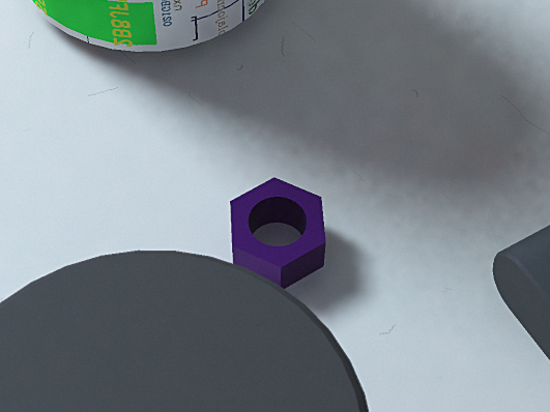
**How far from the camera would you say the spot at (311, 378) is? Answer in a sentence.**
Its depth is about 23.2cm.

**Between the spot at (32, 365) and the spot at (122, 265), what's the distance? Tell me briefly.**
Around 2.6cm, point to point.

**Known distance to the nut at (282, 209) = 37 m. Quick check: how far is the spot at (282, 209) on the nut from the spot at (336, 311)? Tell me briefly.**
About 3.3cm.

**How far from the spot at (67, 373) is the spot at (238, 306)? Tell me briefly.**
roughly 3.4cm

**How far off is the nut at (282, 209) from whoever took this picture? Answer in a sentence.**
37 m can't be right. It looks like about 36.7cm.

